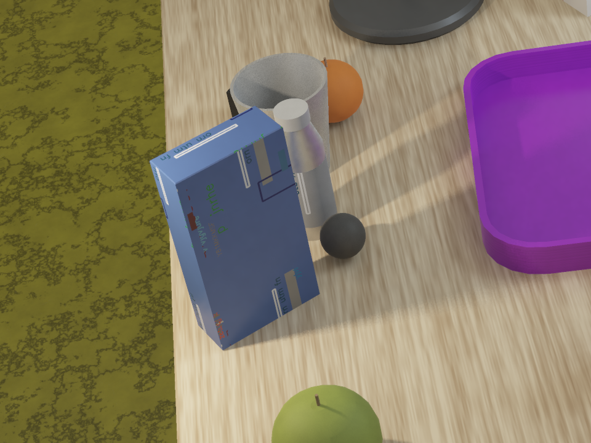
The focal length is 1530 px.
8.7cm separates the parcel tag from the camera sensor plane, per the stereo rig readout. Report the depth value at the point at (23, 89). 298cm
